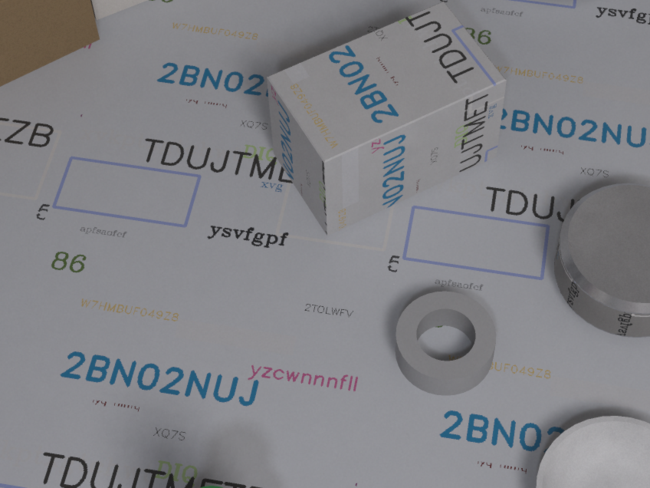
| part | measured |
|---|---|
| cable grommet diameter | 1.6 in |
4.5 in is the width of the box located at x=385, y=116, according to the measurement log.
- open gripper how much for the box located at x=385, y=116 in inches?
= 4.5
